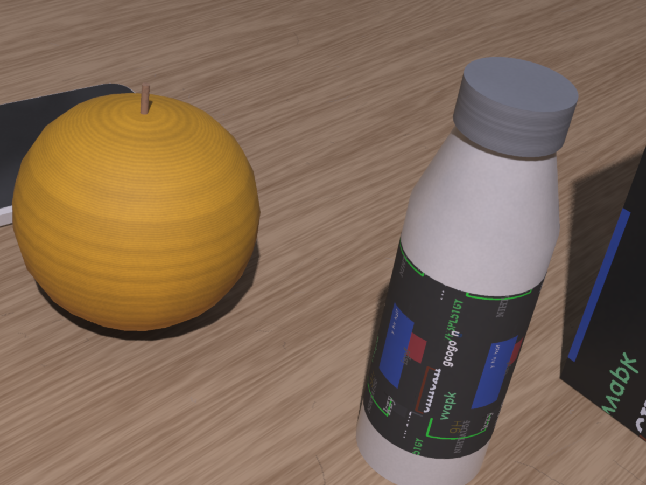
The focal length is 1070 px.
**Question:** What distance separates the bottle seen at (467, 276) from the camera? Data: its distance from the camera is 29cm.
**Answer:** 29cm

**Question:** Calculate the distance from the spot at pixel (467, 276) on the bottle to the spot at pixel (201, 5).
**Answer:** ~37cm

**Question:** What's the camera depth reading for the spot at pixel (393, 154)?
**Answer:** ~51cm

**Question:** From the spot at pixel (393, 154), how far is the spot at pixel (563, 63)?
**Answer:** ~17cm

